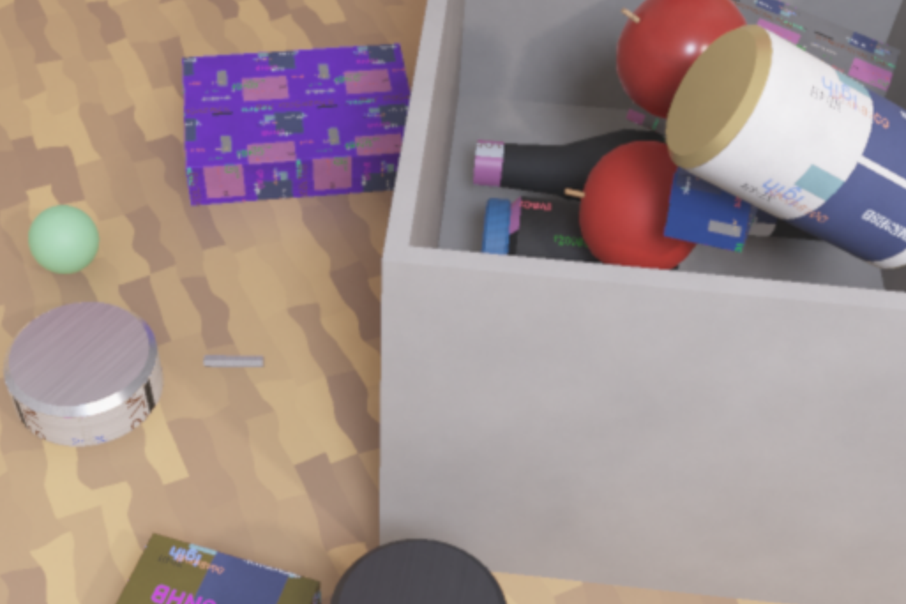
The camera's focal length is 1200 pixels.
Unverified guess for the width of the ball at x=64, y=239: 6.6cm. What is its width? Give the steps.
Depth ≈ 73.5 cm
Endpoints: (29, 239), (98, 239)
Size in pixels = 98 − 29 = 69 px
True size = depth × size in pixels / focal length = 73.5 × 69 / 1200 = 4.2 cm
